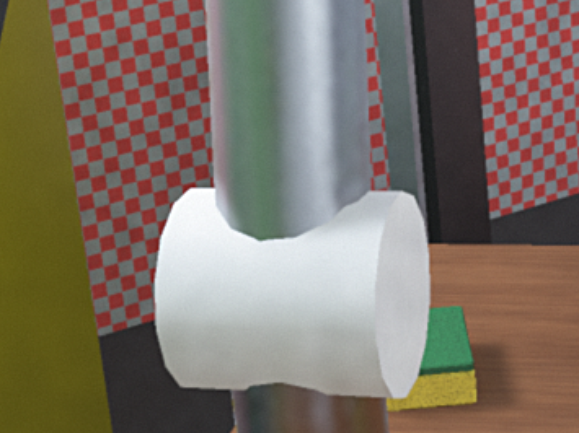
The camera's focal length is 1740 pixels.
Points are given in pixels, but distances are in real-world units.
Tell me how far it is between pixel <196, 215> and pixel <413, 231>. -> approx. 4.3 in
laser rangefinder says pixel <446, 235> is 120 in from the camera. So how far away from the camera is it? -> 120 in
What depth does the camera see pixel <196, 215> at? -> approx. 35.7 in
